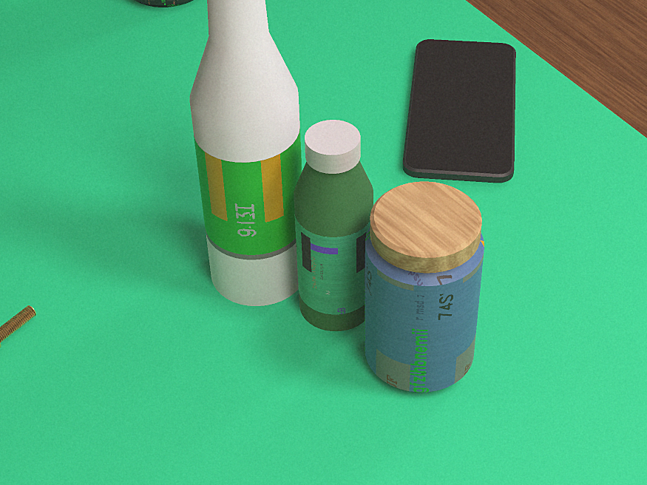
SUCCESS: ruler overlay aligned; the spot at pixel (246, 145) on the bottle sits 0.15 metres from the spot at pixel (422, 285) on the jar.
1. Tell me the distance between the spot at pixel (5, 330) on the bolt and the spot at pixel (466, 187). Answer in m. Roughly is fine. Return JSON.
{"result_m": 0.38}
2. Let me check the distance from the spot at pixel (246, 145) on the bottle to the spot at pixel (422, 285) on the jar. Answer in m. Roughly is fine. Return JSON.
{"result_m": 0.15}
